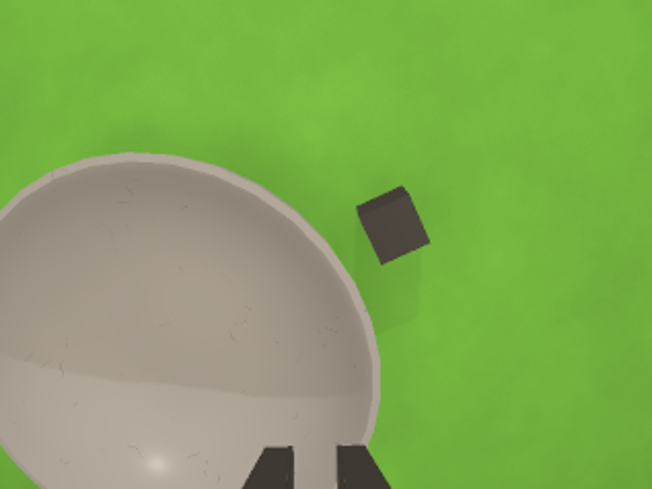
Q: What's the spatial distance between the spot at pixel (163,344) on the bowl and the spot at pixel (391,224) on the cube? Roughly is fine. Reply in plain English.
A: That's roughly 12 cm.
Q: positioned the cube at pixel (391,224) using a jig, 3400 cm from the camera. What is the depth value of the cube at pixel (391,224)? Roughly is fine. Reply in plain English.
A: Roughly 22 cm. The 3400 cm figure must have the wrong number or unit.
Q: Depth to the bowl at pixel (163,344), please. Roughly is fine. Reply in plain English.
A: The camera is 26 cm from the bowl at pixel (163,344).
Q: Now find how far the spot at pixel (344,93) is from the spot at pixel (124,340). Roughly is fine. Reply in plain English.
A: ~16 cm
